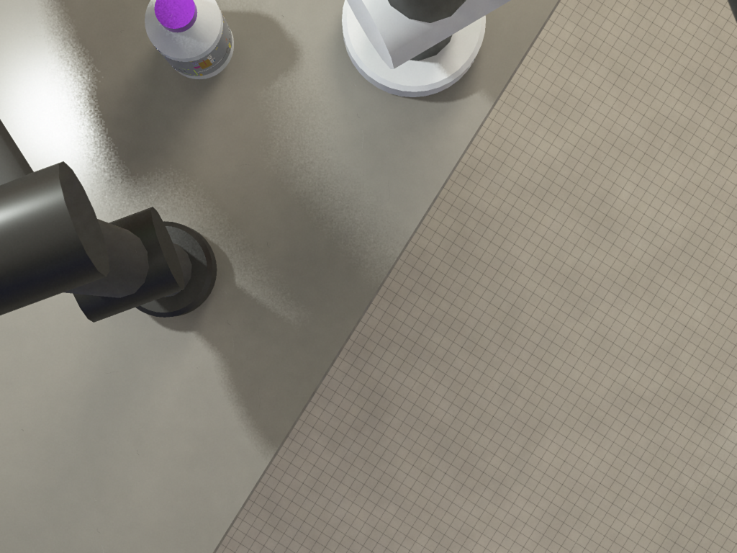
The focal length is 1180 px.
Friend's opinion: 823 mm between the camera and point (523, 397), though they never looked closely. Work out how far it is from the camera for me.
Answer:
1697 mm, roughly.
